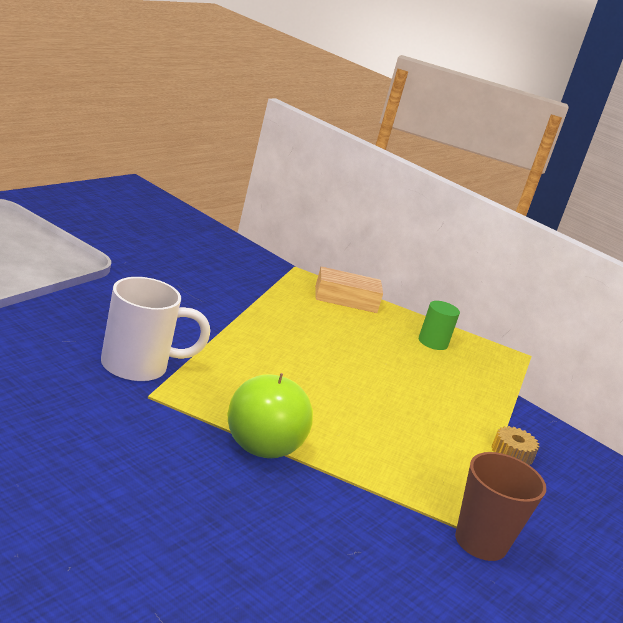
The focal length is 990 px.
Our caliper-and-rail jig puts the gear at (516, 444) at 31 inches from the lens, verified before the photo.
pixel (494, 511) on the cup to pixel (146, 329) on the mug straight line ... 11.3 inches.
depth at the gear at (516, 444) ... 31 inches.
